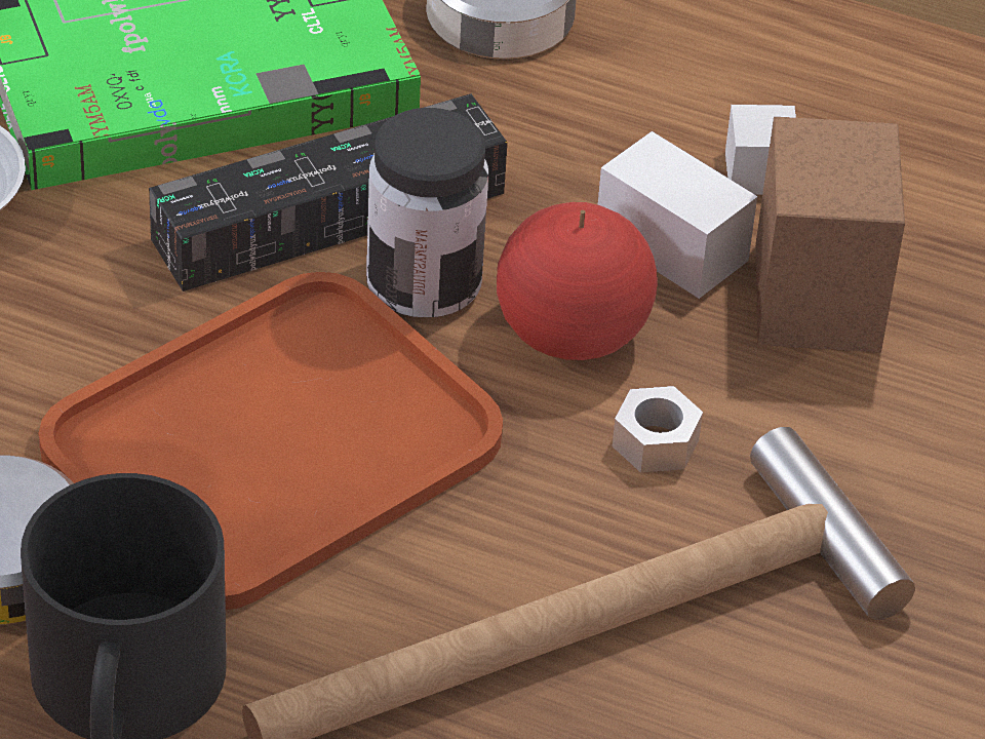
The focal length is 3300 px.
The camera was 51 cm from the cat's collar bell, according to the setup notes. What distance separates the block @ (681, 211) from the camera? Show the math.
True size: about 9.2 cm
Endpoints: (602, 167), (748, 260)
Size in the image = sqrt((748 - 602)^2 + (260 - 167)^2) = 173 px
Distance from the camera = focal length * true size / size in the image = 3300 * 9.2 / 173 = 175.5 cm
